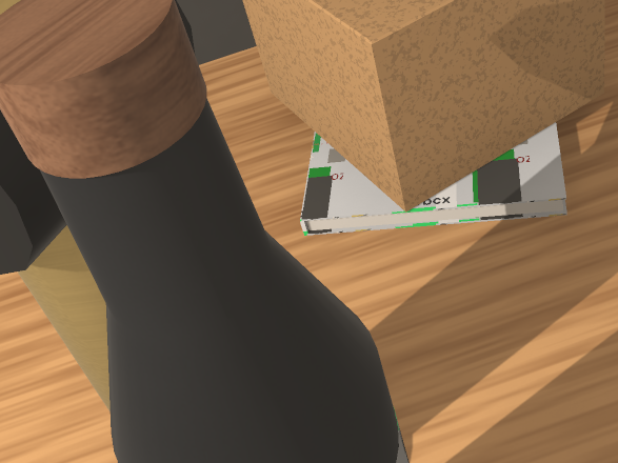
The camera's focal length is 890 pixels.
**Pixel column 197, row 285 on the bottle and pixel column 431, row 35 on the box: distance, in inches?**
9 inches

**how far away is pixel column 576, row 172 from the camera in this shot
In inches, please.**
16 inches

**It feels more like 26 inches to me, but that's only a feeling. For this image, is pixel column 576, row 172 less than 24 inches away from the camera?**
yes

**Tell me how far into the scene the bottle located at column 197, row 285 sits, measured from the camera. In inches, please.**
6 inches

